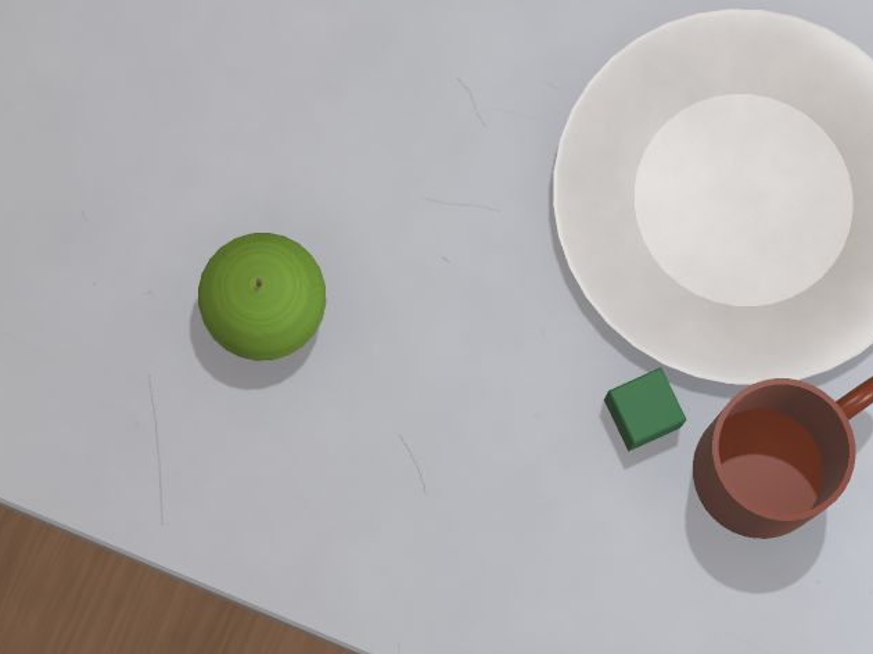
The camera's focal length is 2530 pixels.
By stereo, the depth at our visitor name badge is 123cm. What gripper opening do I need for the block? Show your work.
Depth ≈ 125.7 cm
Edges: (615, 422), (673, 396)
Apparent span = √((673 − 615)² + (422 − 396)²) = 64 px
Physical span = depth × apparent span ÷ focal length = 125.7 × 64 ÷ 2530 = 3.2 cm
